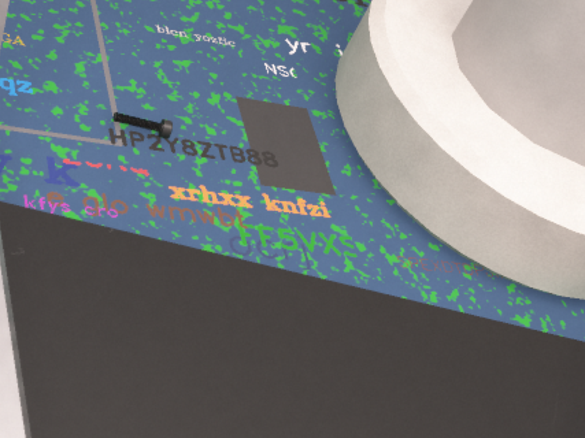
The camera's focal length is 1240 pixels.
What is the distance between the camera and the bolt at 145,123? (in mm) 376
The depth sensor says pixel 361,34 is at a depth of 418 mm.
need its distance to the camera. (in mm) 418
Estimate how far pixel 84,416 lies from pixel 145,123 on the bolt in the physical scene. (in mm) 110
